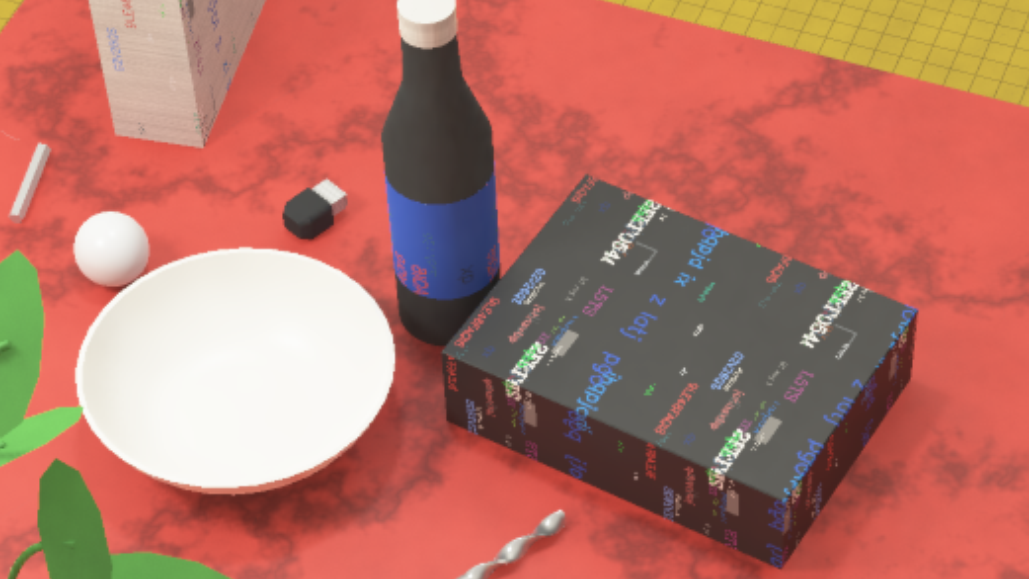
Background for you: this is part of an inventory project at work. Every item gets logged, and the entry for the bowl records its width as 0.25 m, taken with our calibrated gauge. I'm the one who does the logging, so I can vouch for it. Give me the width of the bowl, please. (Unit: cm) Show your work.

Physical size = 25.0 cm (given)
So the width is 25.0 cm.
